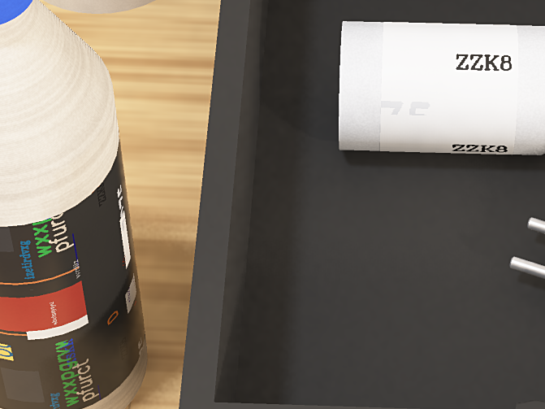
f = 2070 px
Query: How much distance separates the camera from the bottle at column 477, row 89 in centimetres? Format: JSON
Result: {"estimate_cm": 73.7}
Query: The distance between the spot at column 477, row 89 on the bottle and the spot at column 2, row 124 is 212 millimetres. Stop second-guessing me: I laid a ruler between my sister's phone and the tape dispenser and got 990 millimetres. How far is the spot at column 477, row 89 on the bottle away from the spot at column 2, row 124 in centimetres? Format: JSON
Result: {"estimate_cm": 21.2}
